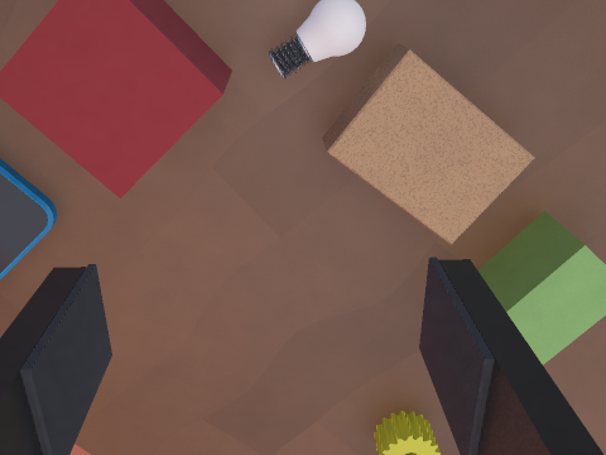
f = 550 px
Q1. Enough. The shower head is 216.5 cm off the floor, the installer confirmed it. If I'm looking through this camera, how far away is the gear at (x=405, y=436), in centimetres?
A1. 30.4 cm

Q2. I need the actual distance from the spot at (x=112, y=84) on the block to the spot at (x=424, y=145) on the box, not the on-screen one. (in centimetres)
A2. 12.4 cm

